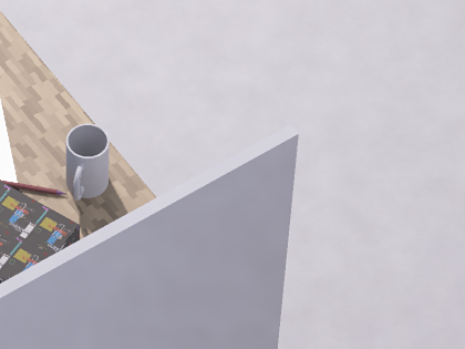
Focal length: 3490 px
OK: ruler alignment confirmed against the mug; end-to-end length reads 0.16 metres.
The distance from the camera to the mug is 7.4 metres.
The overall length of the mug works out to 0.16 metres.
